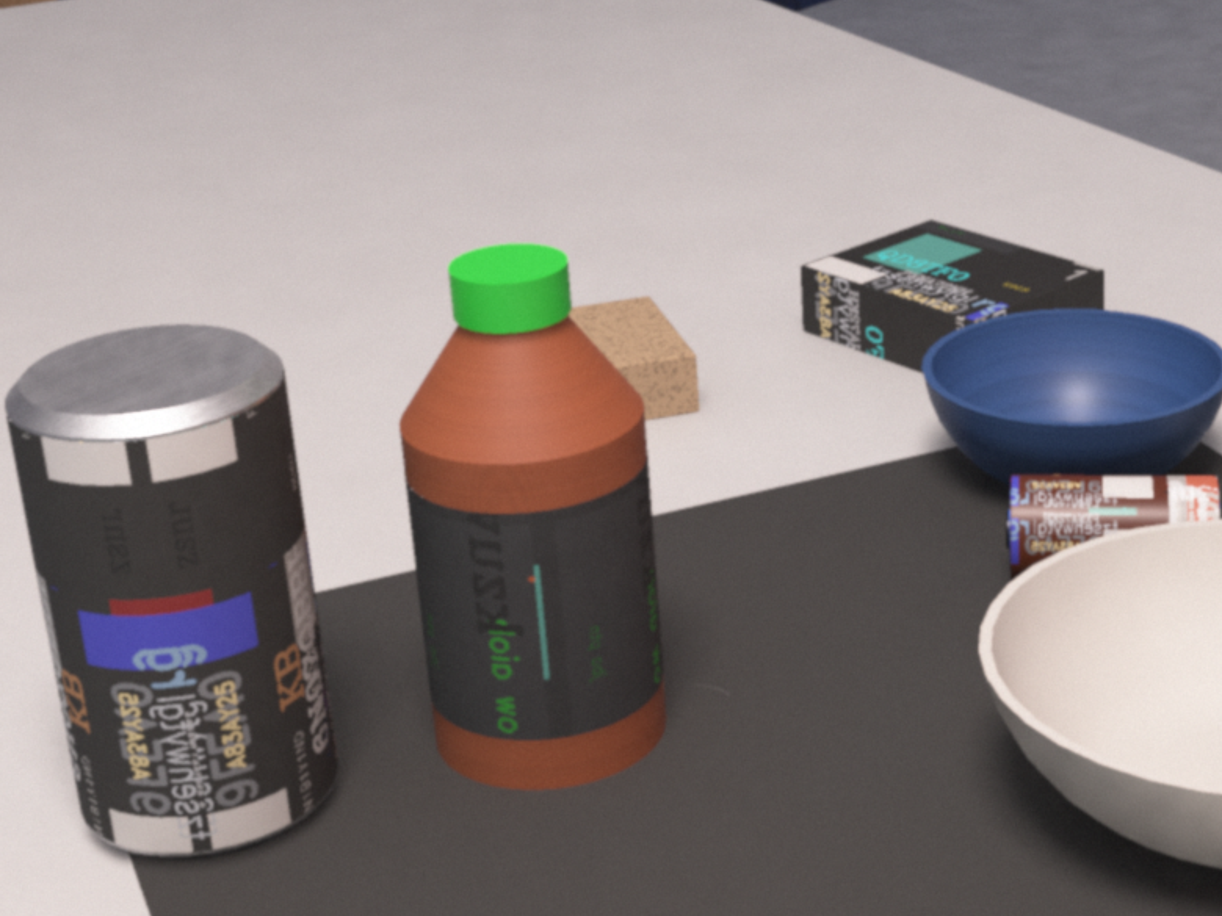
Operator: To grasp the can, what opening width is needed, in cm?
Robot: 6.4 cm
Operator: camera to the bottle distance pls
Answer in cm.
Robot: 58.7 cm
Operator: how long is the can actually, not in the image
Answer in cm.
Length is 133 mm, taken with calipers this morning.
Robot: 13.3 cm
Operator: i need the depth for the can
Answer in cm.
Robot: 55.9 cm
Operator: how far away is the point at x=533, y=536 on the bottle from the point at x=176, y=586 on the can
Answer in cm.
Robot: 8.7 cm
